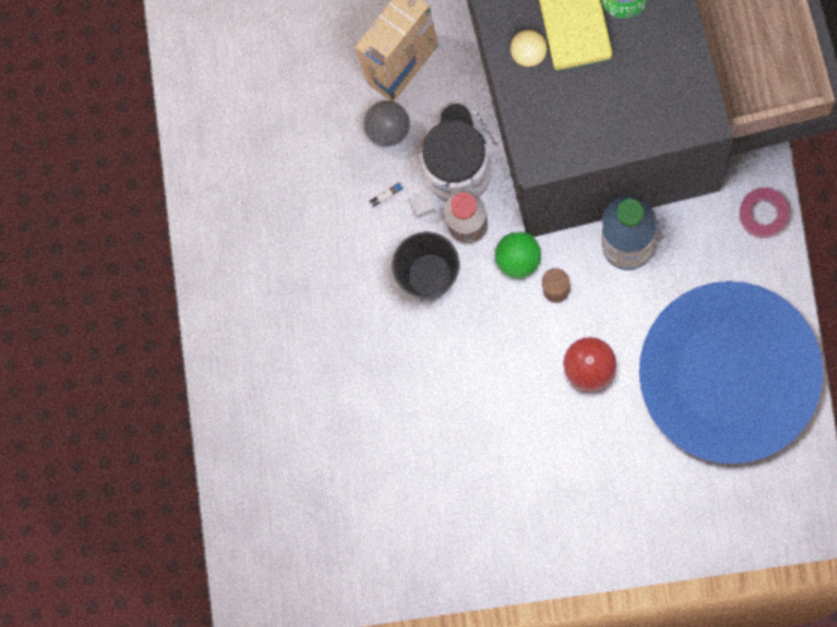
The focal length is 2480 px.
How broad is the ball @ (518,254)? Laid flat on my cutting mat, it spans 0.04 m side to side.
0.04 m
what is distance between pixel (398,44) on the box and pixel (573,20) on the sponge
approximately 0.18 m
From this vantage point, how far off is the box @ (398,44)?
approximately 2.14 m
